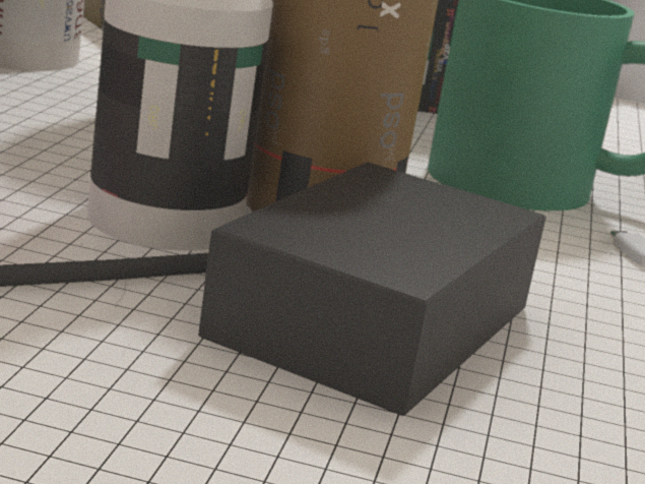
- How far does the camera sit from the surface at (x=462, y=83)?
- about 52.7 centimetres
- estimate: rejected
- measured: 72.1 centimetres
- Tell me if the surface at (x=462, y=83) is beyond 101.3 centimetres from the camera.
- no
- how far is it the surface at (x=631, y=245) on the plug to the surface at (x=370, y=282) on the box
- about 26.2 centimetres
